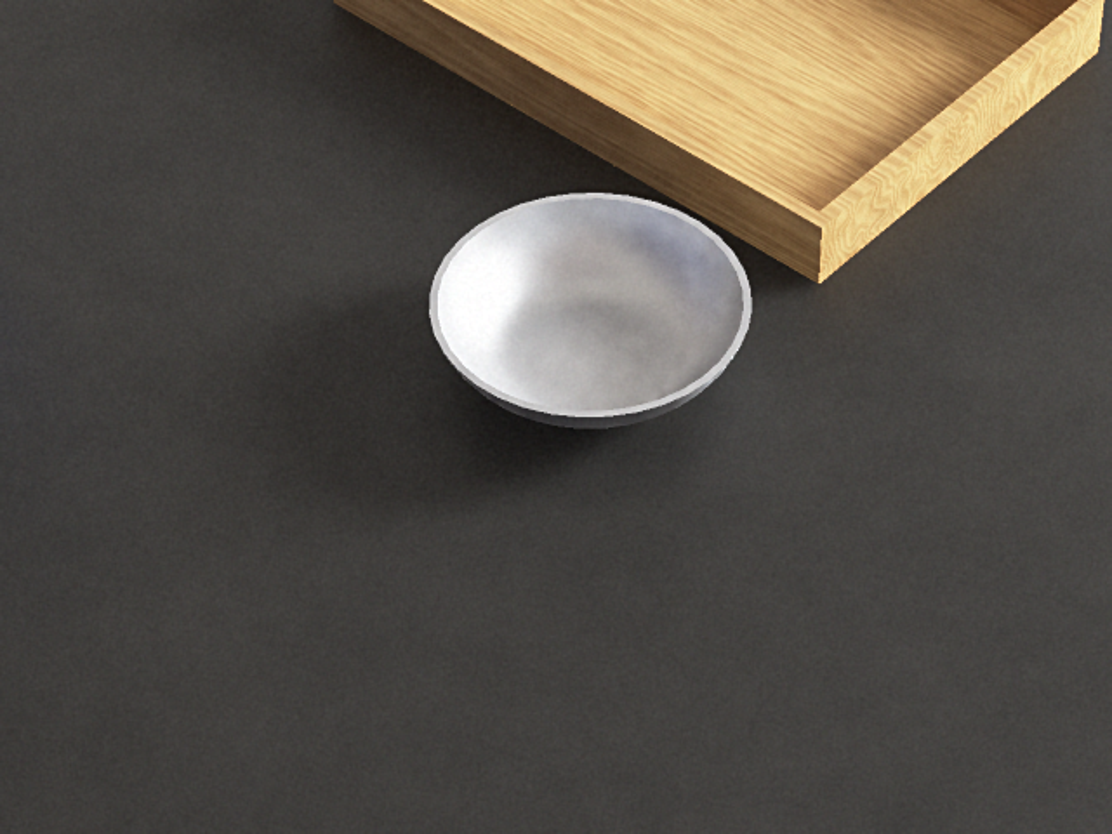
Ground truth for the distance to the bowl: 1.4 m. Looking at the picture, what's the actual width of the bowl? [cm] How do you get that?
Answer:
Distance = 140.0 cm, as given
Endpoints: (430, 311), (751, 311)
Size in the image = 751 - 430 = 321 px
Focal length ≈ 3750 px
Real size = distance * size in the image / focal length = 140.0 * 321 / 3750 = 12.0 cm
